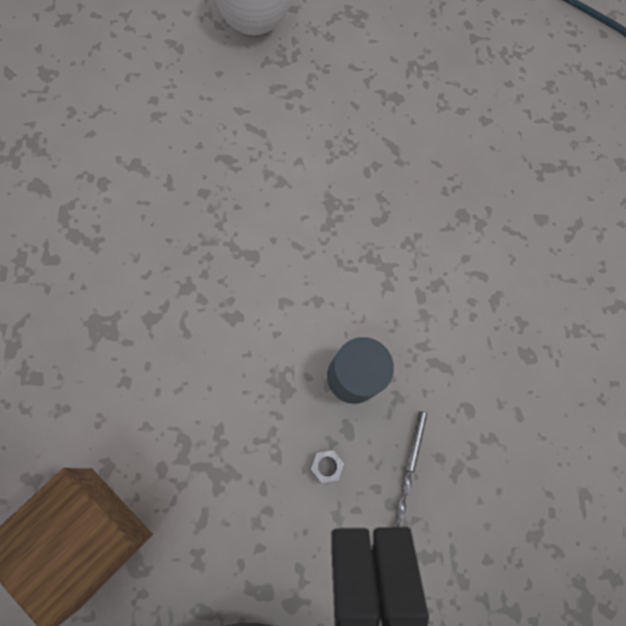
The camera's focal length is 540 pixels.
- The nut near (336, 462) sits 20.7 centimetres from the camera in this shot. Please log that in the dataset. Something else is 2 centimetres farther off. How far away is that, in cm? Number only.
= 22.7
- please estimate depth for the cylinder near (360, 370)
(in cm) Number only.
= 20
